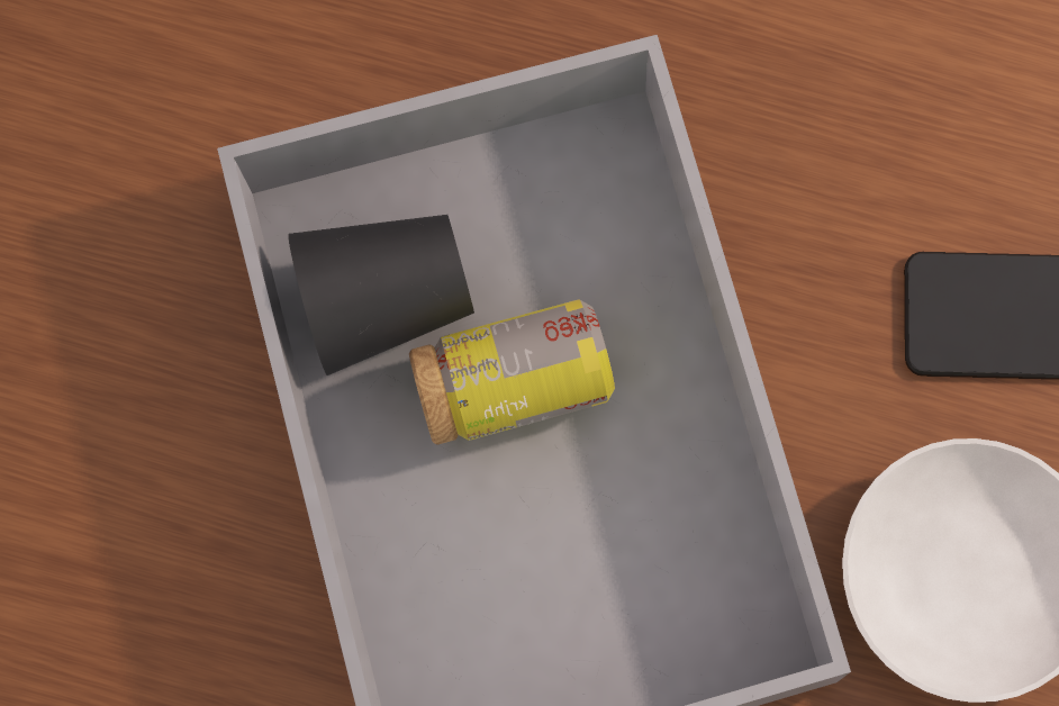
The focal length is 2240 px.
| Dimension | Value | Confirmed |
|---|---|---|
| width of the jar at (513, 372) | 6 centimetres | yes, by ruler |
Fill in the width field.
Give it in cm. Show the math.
True size = 6.0 cm (from the question)
Answer: 6.0 cm
